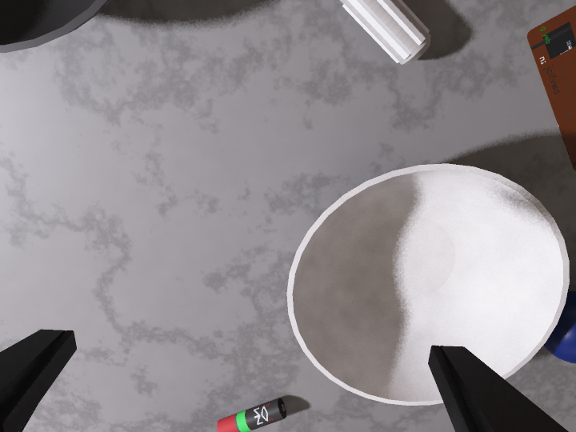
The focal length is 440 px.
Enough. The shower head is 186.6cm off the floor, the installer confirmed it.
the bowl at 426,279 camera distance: 27.6cm
